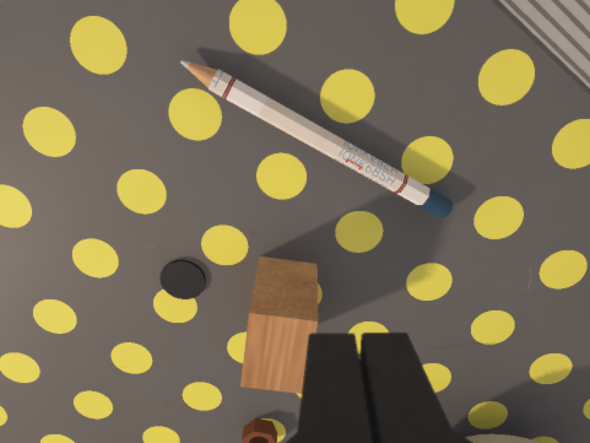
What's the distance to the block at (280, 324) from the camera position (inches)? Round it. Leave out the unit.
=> 7
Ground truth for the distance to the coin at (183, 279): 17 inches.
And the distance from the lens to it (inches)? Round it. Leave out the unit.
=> 17
